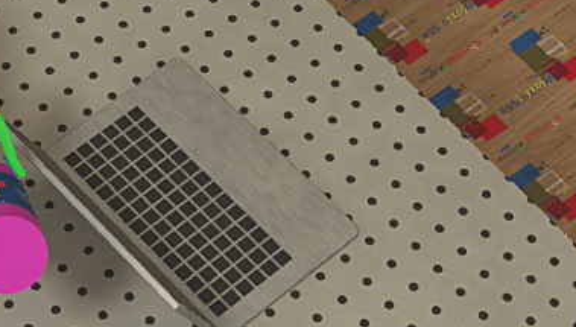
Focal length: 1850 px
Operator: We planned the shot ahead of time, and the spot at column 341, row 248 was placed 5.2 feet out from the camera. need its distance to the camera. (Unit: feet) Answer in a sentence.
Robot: No need to estimate: it's 5.2 feet.
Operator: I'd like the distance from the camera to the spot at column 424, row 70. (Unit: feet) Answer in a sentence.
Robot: It's 8.2 feet away.
